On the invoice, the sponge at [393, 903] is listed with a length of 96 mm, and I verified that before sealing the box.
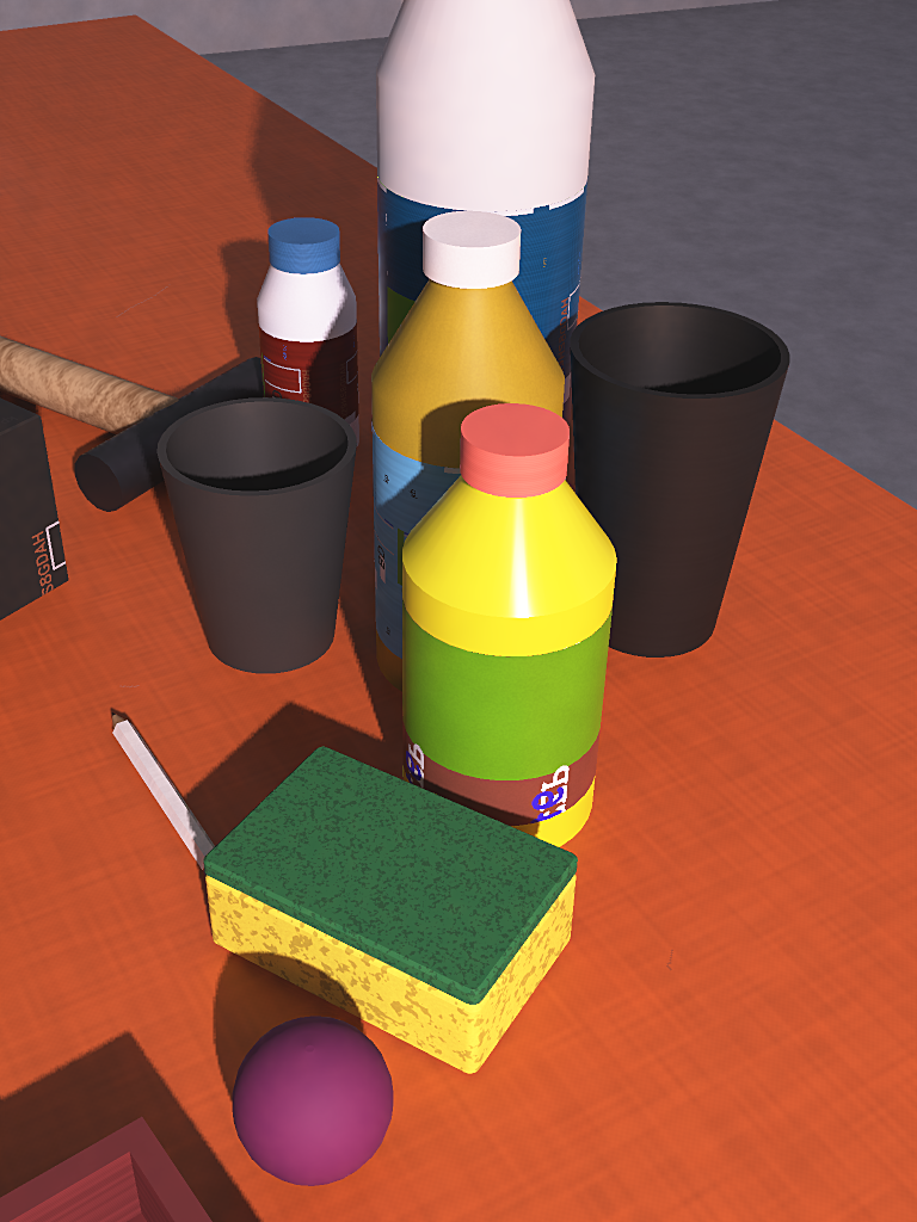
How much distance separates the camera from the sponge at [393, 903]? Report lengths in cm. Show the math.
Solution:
Real size = 9.6 cm, as given
Edge pixels: (242, 820), (544, 975)
Apparent size = √((544 - 242)² + (975 - 820)²) = 339 px
Focal length ≈ 1450 px
Depth = focal length · real size / apparent size = 1450 · 9.6 / 339 = 41.1 cm
